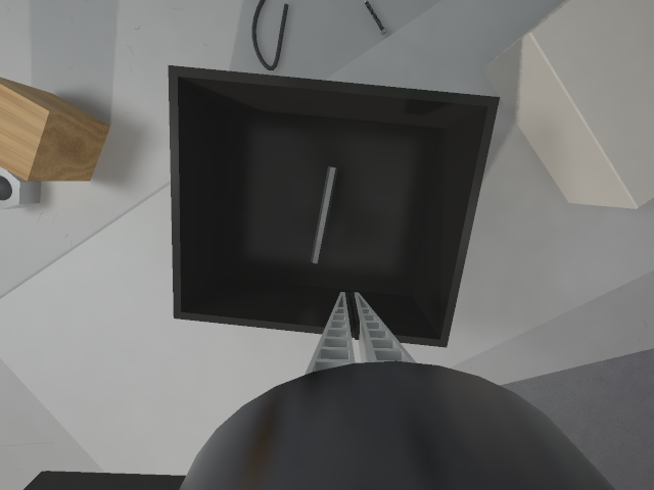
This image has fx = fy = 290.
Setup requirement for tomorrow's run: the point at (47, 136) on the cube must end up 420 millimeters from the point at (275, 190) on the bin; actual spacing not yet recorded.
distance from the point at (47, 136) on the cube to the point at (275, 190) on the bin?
153 millimeters.
